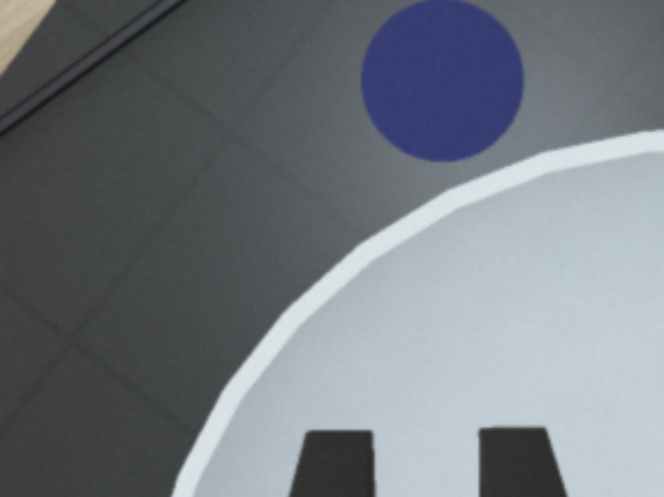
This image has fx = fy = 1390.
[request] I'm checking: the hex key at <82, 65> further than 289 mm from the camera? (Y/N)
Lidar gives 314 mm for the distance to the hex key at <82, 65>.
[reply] Y
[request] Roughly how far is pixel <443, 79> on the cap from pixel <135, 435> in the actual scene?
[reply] approx. 116 mm
